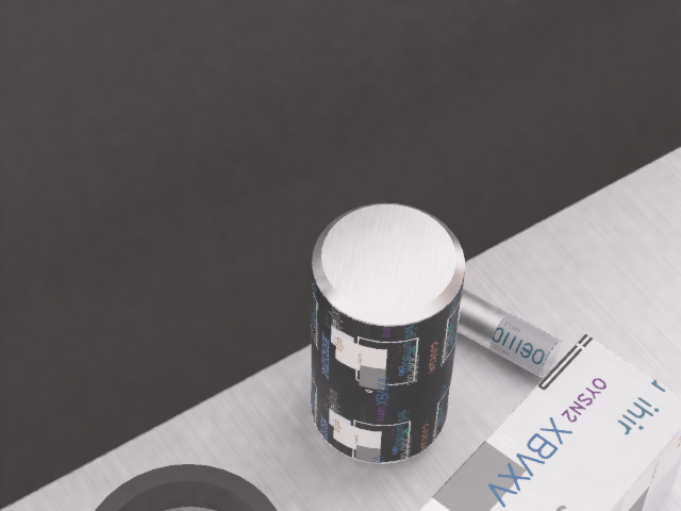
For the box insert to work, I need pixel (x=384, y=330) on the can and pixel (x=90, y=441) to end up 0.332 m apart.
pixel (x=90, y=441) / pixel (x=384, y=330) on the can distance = 0.375 m.
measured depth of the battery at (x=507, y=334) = 0.831 m.
